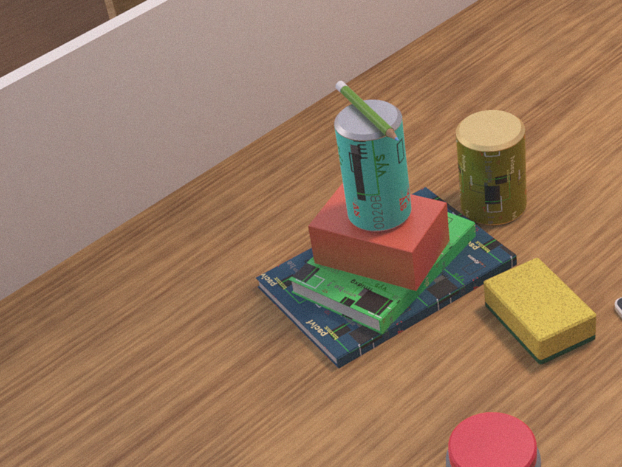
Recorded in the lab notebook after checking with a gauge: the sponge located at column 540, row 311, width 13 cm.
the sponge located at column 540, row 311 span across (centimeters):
13
